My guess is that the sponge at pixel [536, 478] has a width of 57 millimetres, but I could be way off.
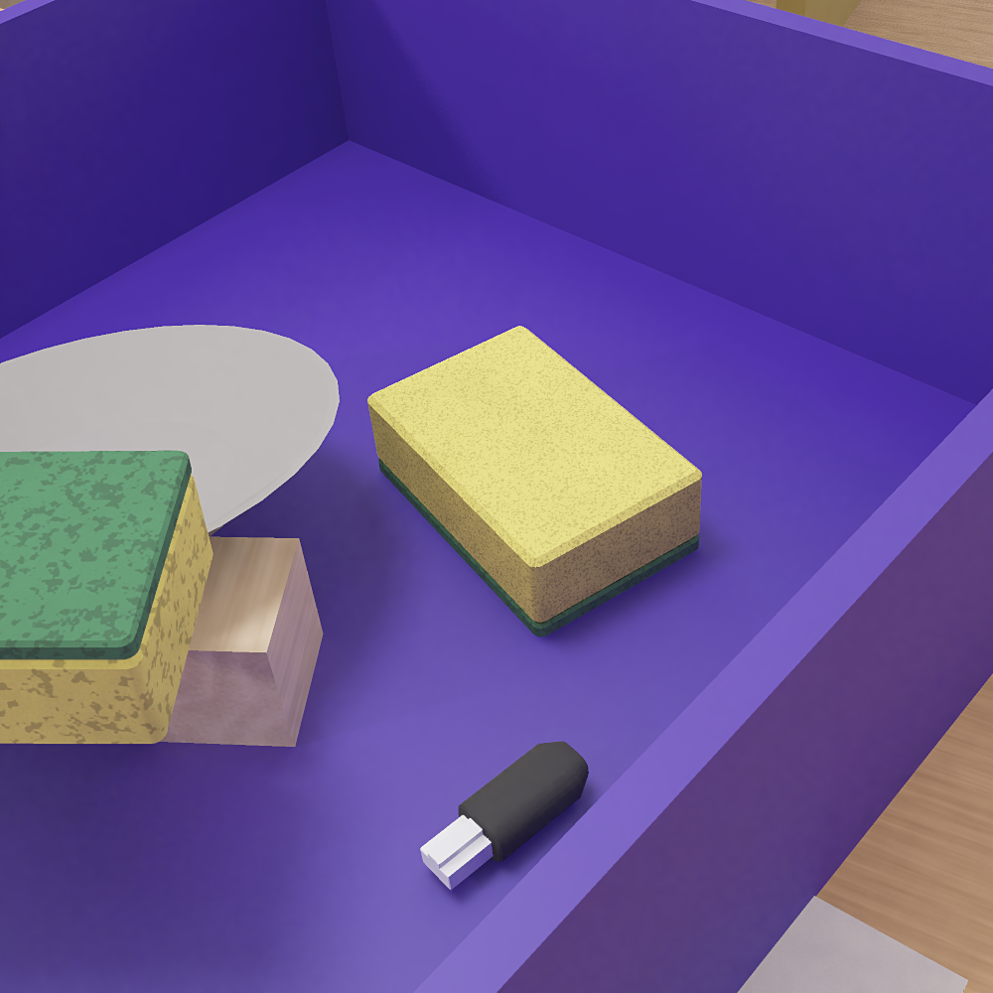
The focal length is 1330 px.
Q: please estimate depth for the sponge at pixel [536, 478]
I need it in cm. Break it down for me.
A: Real size ≈ 7.2 cm
Edge pixels: (452, 548), (612, 399)
Size in the image = sqrt((612 - 452)^2 + (548 - 399)^2) = 219 px
Depth = focal length * real size / size in the image = 1330 * 7.2 / 219 = 43.7 cm
